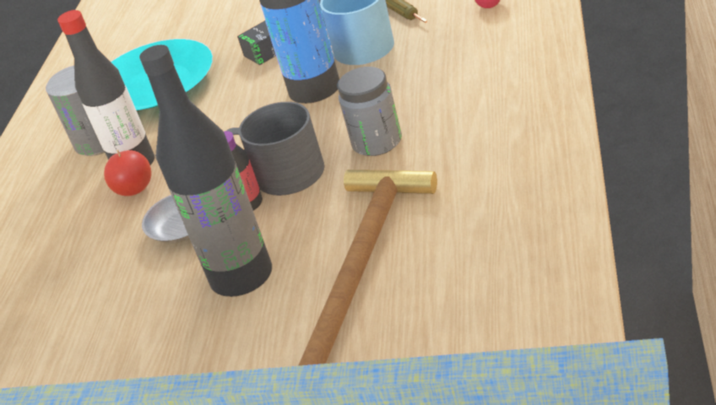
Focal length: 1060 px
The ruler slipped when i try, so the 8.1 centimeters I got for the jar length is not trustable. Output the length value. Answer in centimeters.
Roughly 11.1 centimeters
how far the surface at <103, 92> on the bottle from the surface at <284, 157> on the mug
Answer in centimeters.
Roughly 25.8 centimeters
